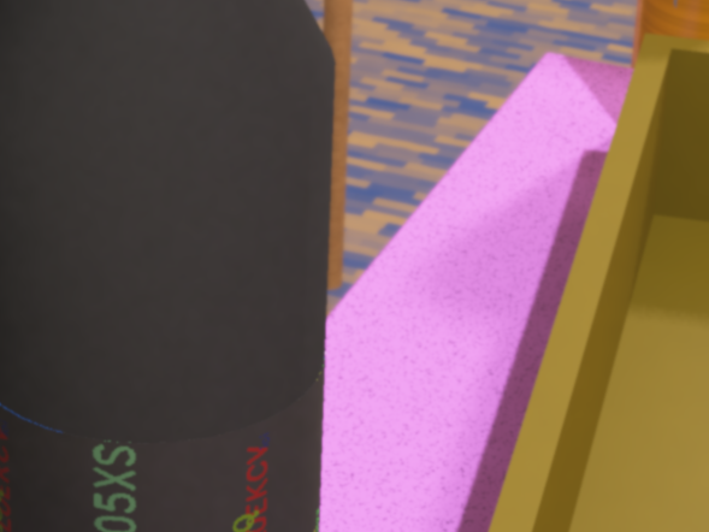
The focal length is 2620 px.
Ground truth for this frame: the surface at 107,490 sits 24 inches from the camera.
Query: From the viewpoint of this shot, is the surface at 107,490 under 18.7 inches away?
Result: no
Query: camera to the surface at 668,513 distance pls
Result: The distance between the lens and the surface at 668,513 is 33.7 inches.
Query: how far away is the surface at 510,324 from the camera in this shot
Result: Measured from the camera, the surface at 510,324 is 38 inches away.
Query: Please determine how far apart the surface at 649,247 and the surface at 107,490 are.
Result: A straight line from the surface at 649,247 to the surface at 107,490 would be 17.5 inches long.
